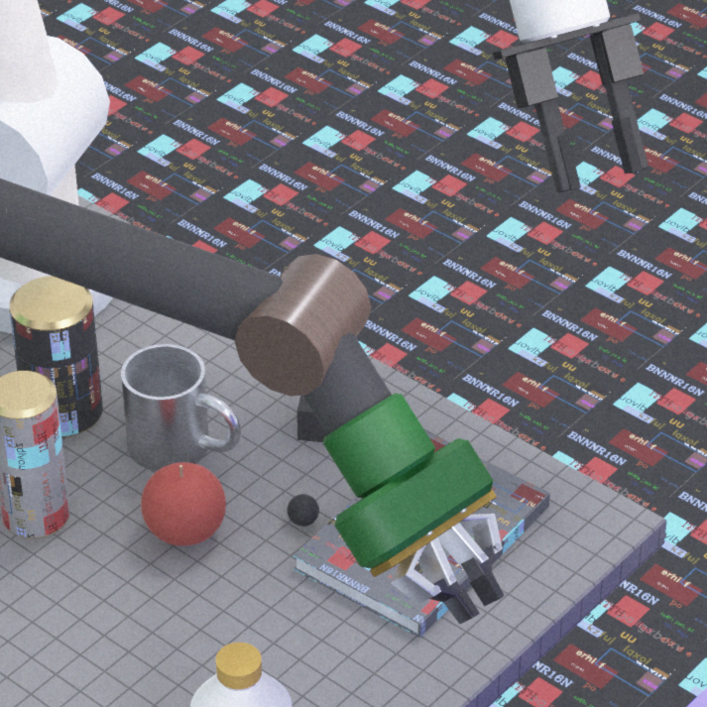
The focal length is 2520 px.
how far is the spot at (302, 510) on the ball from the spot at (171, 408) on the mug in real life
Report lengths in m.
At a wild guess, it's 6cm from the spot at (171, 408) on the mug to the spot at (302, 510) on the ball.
0.13 meters.

